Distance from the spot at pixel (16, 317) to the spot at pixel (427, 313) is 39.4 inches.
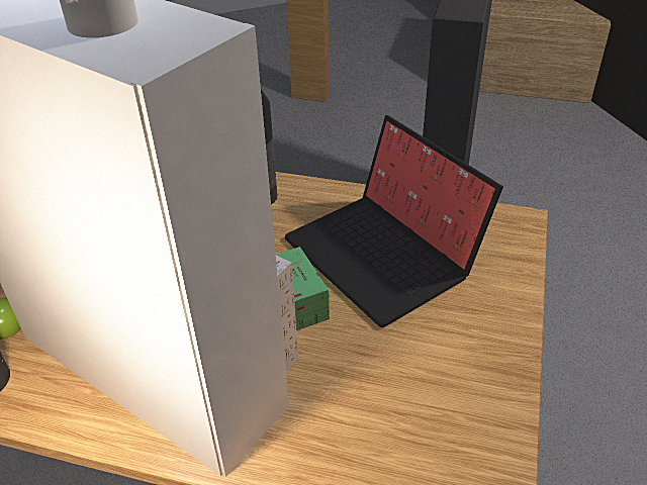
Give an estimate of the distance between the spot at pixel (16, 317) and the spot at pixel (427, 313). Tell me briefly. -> Straight line: 39.4 inches.
